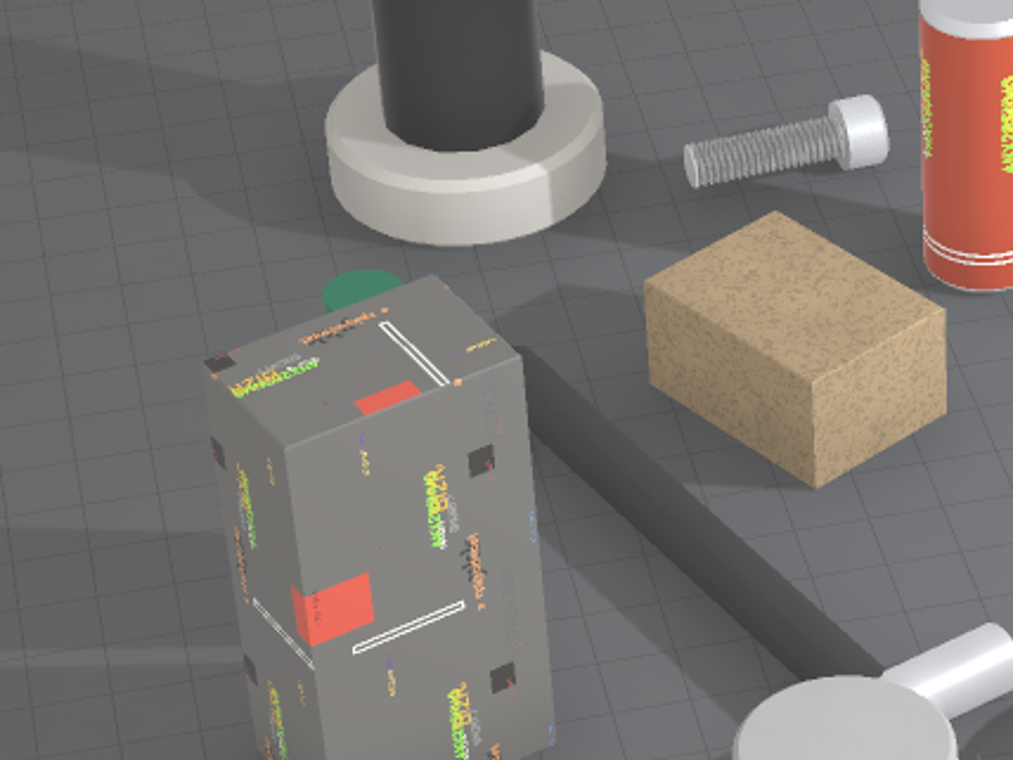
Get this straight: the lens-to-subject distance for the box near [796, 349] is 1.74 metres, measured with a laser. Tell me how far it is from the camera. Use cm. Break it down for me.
Depth = 174.0 cm, as given
So the depth is 174.0 cm.
